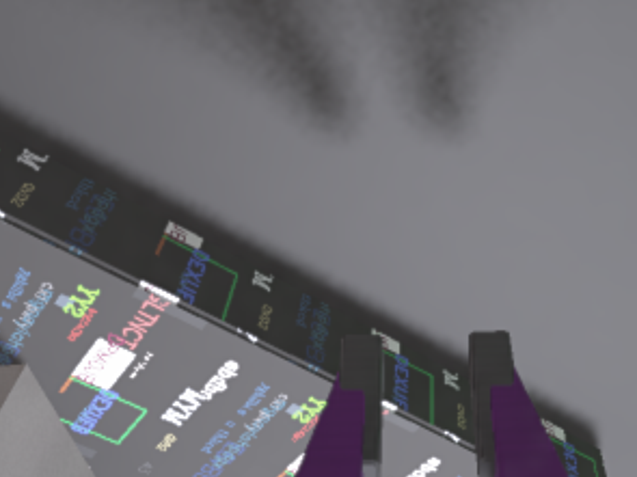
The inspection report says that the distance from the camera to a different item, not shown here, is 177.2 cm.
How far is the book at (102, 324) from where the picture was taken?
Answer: 16.6 cm.
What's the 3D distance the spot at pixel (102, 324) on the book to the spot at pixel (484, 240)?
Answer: 8.1 cm.
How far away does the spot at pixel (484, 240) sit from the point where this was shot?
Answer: 16.5 cm.
